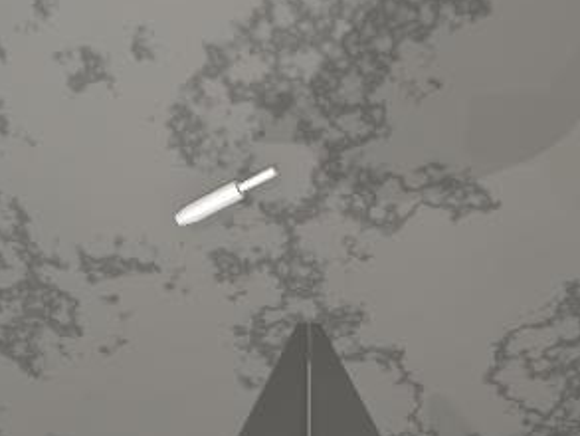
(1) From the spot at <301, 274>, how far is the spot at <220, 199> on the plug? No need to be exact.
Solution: approximately 2 in
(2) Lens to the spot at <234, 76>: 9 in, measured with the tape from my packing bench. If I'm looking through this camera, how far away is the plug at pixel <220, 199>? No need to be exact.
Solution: approximately 10 in
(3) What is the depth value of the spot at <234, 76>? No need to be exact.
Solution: 9 in
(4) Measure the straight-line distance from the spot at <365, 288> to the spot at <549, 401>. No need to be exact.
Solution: approximately 5 in
